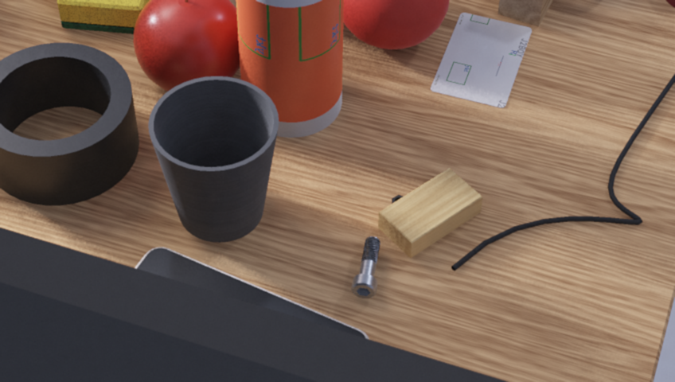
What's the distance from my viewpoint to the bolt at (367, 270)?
0.854 metres, roughly.
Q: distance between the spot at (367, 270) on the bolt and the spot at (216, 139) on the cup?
Just about 0.133 metres.
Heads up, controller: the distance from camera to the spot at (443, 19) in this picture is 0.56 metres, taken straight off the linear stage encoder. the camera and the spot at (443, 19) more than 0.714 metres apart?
no
